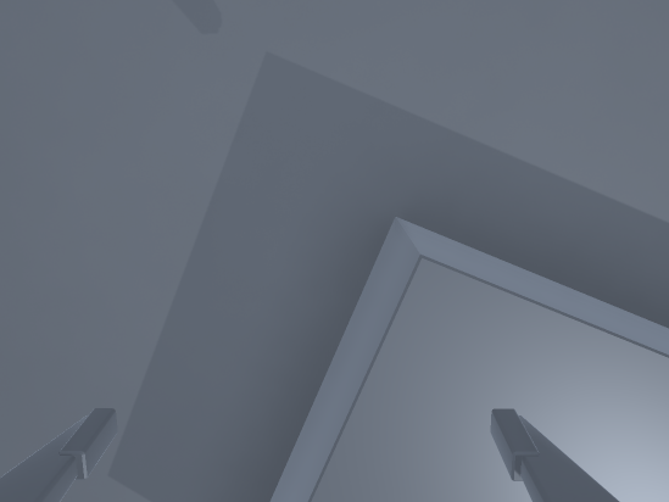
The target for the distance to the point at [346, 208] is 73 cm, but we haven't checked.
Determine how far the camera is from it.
26 cm or so.

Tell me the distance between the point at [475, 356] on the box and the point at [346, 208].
Just about 9 cm.

